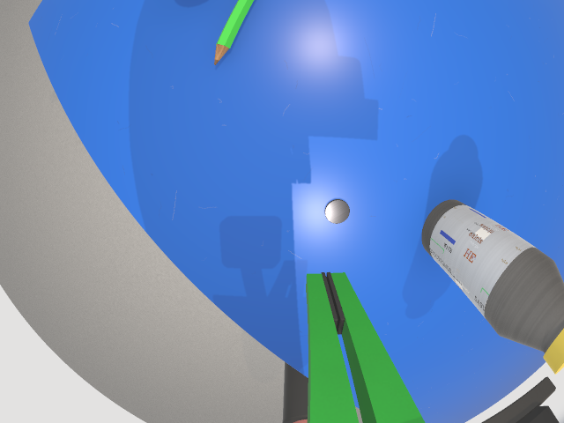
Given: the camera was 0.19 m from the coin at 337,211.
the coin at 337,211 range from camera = 0.19 m
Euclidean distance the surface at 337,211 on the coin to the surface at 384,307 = 0.13 m
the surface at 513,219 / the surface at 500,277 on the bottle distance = 0.18 m
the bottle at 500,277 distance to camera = 0.1 m
